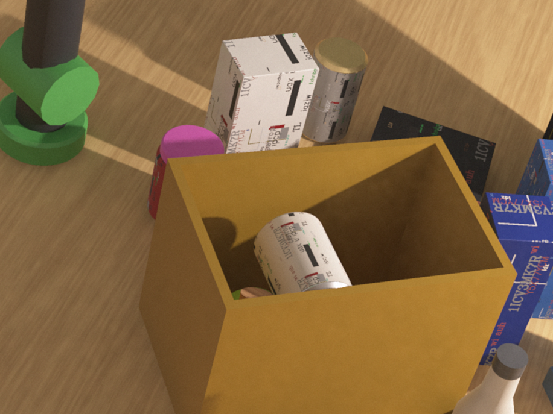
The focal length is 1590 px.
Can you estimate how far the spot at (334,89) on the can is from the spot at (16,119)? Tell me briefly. roughly 38 cm
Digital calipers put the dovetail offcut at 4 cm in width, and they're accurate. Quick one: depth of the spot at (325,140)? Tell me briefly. Close to 195 cm.
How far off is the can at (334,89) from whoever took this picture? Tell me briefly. Maybe 190 cm.
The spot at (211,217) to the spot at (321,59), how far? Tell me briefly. About 34 cm.
